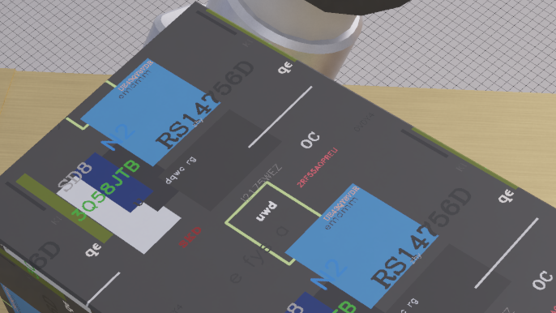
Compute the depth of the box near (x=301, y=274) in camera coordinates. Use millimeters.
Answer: 420 millimetres
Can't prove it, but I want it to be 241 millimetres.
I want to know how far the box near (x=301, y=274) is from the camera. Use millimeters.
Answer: 420 millimetres
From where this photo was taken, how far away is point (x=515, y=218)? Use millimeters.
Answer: 422 millimetres
